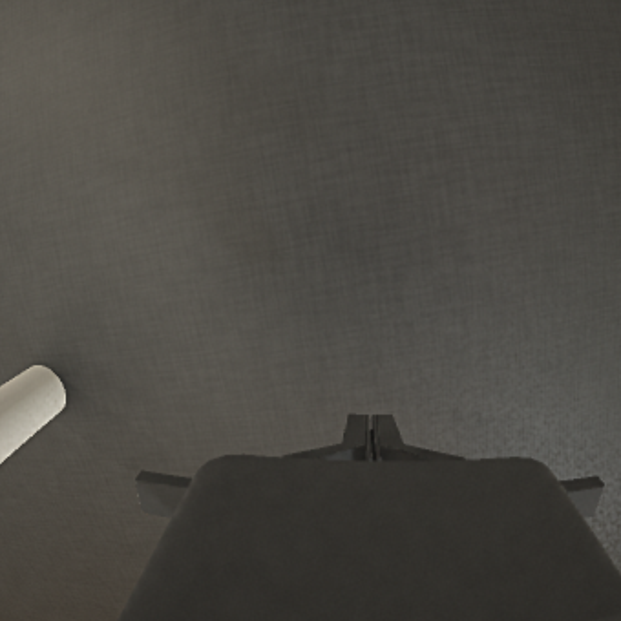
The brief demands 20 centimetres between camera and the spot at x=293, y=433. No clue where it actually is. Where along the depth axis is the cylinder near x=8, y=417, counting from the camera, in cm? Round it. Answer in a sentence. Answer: Its depth is about 18 centimetres.
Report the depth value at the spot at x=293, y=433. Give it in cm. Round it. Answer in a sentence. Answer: It's 22 centimetres away.
